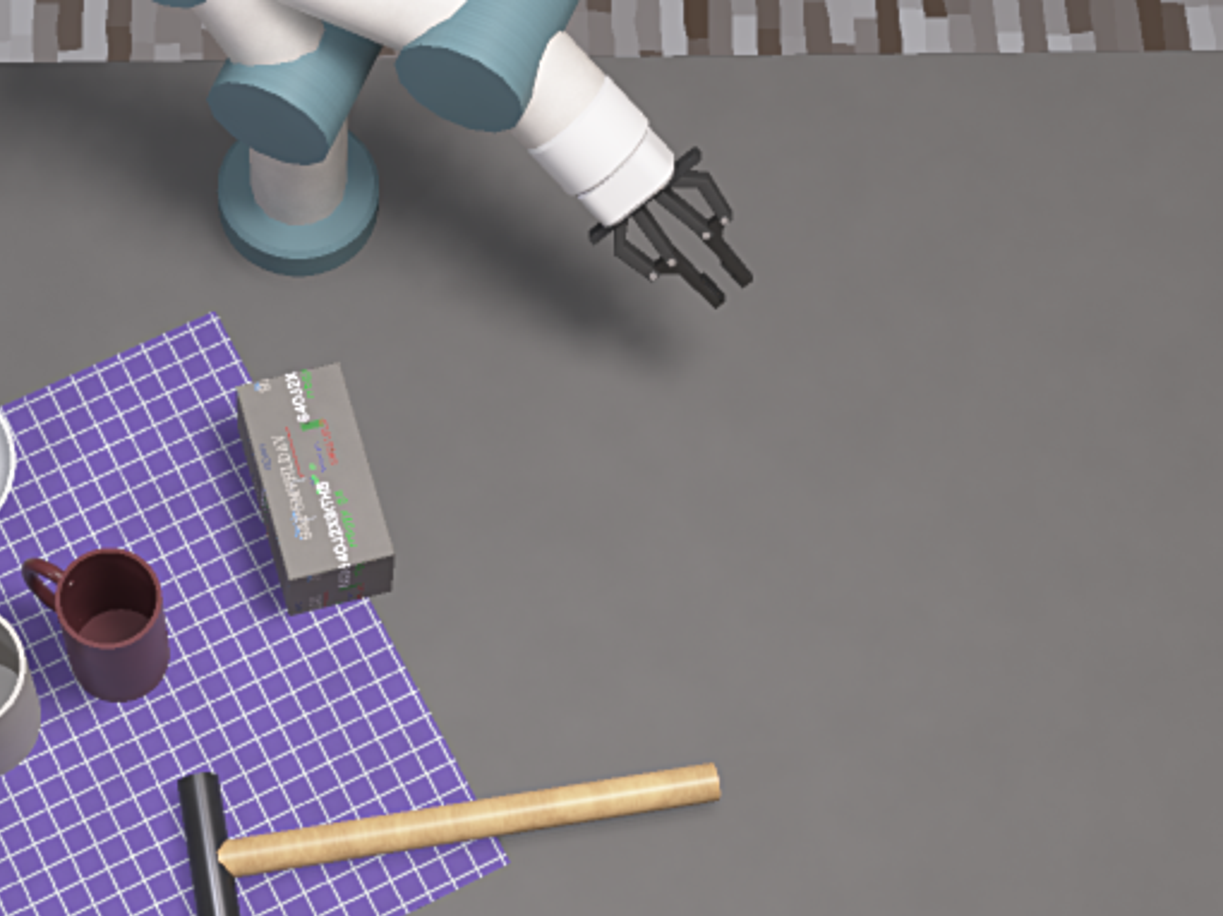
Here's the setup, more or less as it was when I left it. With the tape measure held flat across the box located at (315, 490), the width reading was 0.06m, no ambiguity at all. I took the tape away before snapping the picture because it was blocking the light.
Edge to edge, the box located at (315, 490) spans 0.06m.
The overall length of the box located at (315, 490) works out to 0.13m.
